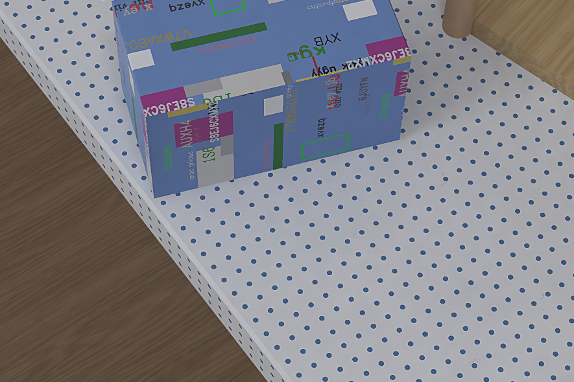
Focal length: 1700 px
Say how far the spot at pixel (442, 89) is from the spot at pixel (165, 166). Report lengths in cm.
15.2 cm or so.
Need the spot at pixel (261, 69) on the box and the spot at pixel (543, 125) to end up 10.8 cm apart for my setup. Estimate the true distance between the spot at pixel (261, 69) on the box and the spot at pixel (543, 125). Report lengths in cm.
I get 16 cm.
